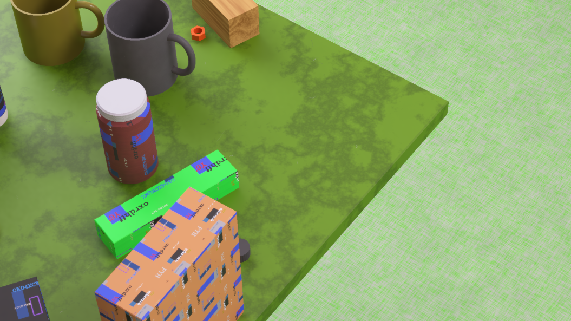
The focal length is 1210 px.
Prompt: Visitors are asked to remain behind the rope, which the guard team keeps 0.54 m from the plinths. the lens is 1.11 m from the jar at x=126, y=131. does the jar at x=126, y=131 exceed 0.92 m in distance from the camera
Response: yes

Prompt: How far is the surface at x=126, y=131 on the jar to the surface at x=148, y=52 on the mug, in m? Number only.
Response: 0.12

